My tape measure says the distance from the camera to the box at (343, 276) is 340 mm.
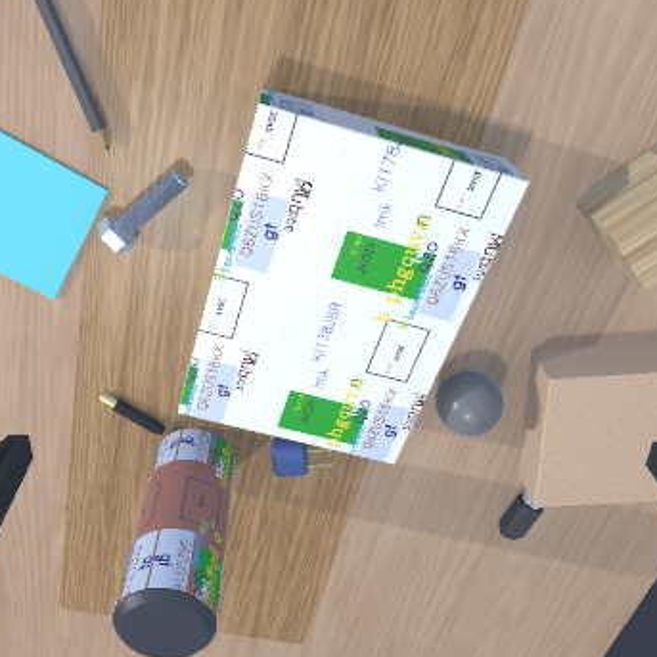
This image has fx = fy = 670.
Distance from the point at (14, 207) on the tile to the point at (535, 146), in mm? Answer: about 280 mm
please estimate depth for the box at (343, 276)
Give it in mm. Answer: 340 mm
